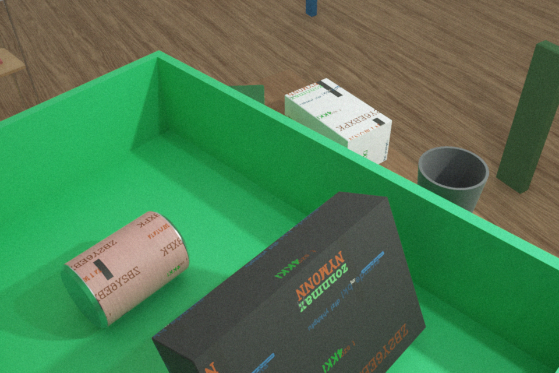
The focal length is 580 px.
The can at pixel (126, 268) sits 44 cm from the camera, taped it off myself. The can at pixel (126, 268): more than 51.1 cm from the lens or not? Nope.
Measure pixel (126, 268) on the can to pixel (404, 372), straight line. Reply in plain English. 22.2 cm
